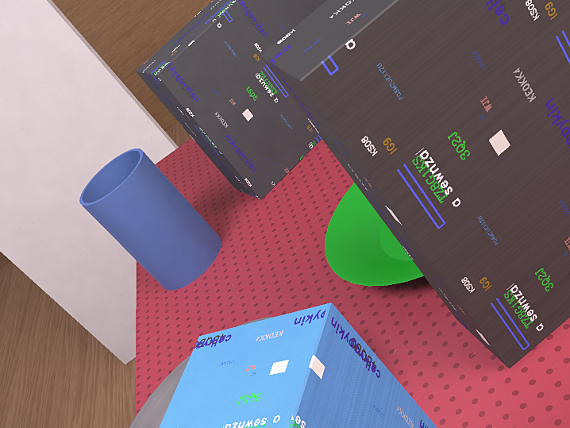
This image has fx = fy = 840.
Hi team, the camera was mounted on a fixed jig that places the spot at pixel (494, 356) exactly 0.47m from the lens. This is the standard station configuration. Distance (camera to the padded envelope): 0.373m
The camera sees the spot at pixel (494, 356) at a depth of 0.47m.
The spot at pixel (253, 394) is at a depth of 0.279m.
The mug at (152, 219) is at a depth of 0.716m.
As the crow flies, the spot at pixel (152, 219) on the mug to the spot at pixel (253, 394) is 0.452m.
